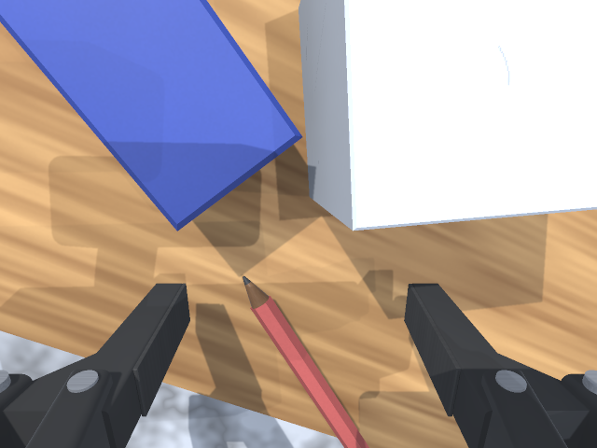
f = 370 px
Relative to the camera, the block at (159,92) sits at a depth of 79 millimeters.
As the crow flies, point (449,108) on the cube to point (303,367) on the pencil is 89 millimeters.
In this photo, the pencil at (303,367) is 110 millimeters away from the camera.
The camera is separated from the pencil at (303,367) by 110 millimeters.
